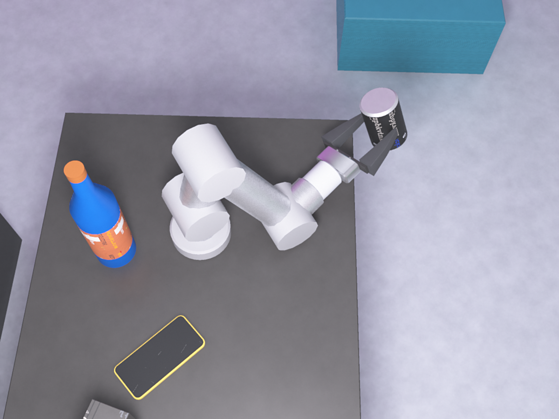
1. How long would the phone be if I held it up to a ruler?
~0.152 m
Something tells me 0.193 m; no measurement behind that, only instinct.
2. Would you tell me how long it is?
~0.152 m
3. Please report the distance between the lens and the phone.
~1.166 m
